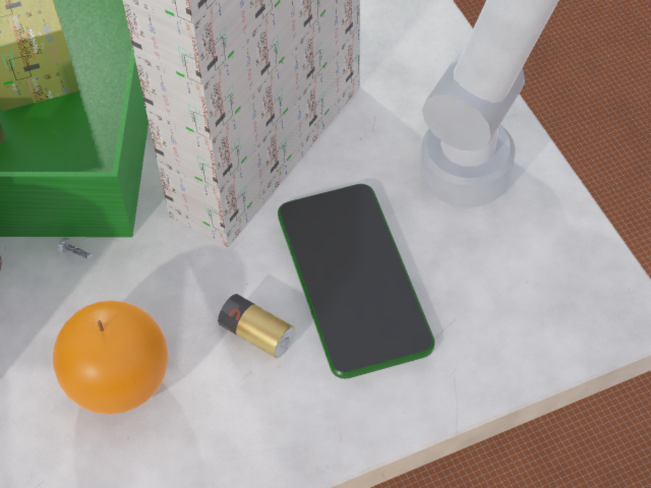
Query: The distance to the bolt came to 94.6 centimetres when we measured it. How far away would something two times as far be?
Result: That would be 189.2 centimetres.
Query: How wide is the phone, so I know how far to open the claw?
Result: 7.8 centimetres wide.
